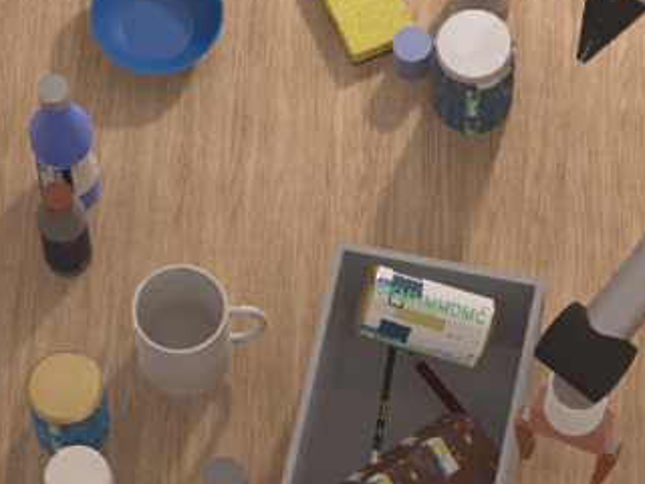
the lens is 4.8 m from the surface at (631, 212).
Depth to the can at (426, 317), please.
4.53 m

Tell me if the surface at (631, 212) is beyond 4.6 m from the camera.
Yes

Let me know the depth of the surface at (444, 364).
4.73 m

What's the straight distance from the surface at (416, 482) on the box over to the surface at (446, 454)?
0.04 m

